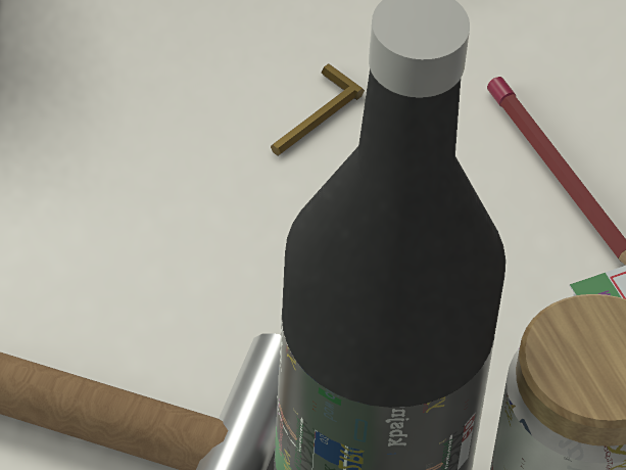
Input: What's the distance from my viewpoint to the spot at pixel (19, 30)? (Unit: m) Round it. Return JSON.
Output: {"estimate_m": 1.13}
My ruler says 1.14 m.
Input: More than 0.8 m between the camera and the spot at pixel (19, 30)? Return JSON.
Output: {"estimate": true}
